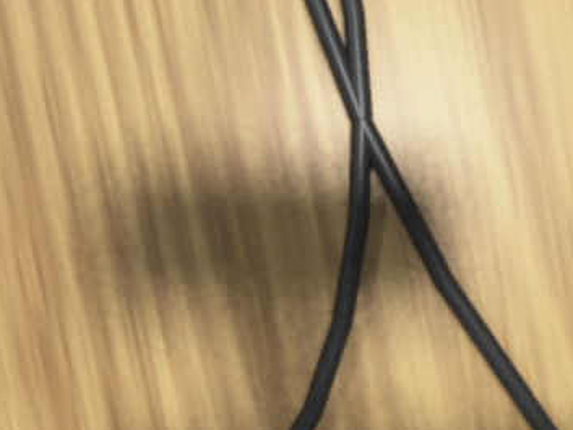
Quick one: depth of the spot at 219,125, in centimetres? 13.2 centimeters
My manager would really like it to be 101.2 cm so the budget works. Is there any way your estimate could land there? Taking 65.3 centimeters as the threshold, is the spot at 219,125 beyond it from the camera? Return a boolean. false
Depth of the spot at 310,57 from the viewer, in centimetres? 12.9 centimeters
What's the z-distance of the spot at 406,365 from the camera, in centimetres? 13.1 centimeters
